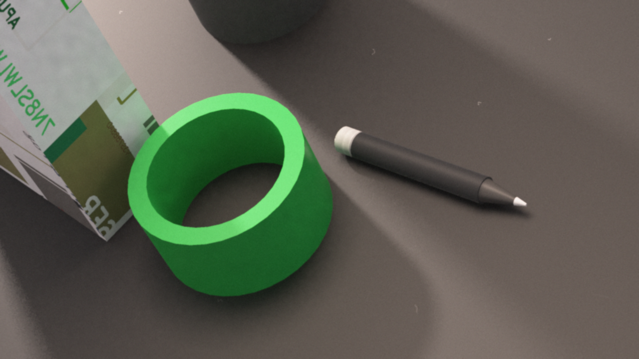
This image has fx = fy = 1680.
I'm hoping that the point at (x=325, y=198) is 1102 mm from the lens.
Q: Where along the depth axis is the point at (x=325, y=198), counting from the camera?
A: 874 mm
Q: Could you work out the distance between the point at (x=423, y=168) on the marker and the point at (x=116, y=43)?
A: 243 mm
